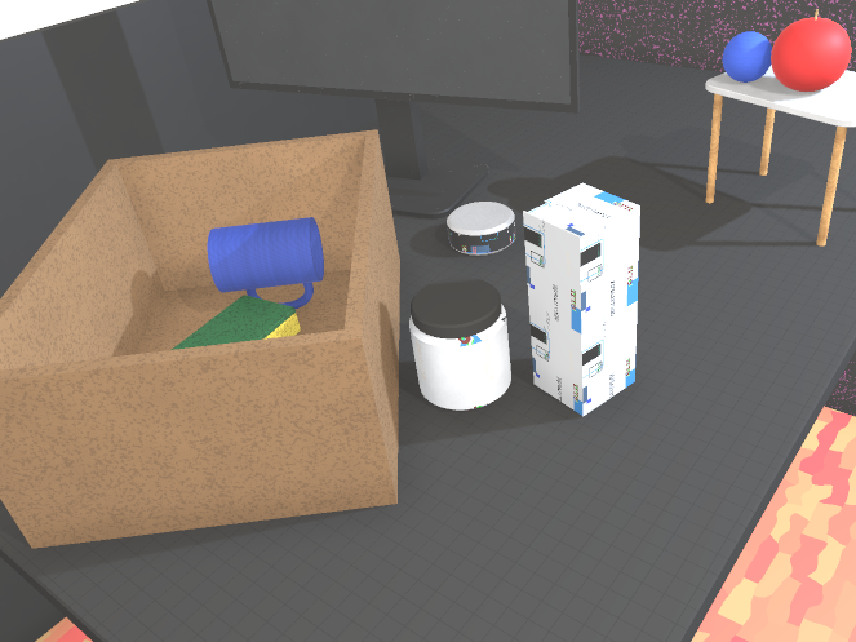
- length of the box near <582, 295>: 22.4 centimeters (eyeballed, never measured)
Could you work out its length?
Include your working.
Depth ≈ 69.7 cm
Opposite edges: (581, 184), (581, 415)
Apparent span = 415 - 184 = 231 px
Focal length ≈ 790 px
Physical span = depth × apparent span / focal length = 69.7 × 231 / 790 = 20.4 cm
